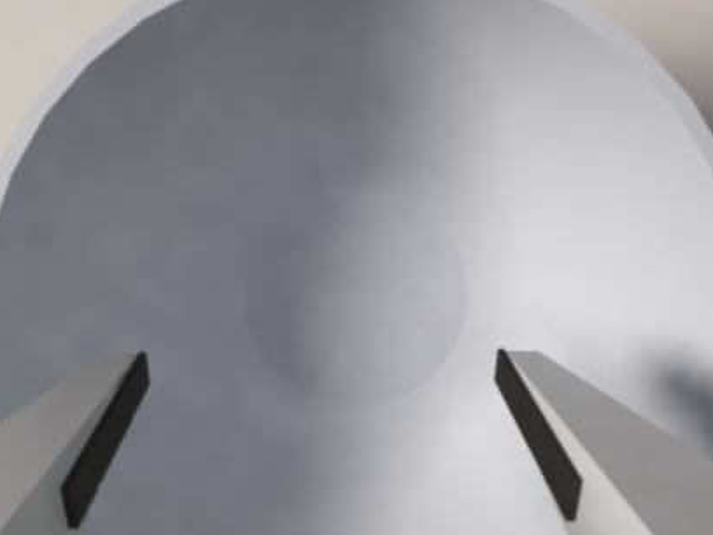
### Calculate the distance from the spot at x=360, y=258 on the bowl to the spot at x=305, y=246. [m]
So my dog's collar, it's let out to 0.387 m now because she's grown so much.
about 0.015 m

